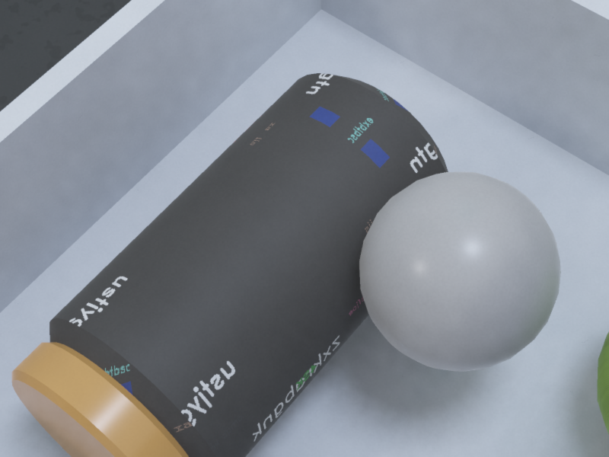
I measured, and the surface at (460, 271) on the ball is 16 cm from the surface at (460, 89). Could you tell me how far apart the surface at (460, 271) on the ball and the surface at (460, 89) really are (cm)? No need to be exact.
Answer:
16 cm
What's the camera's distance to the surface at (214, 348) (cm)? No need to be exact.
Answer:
31 cm
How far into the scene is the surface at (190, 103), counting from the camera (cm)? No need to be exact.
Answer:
42 cm
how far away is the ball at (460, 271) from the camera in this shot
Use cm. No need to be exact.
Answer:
30 cm
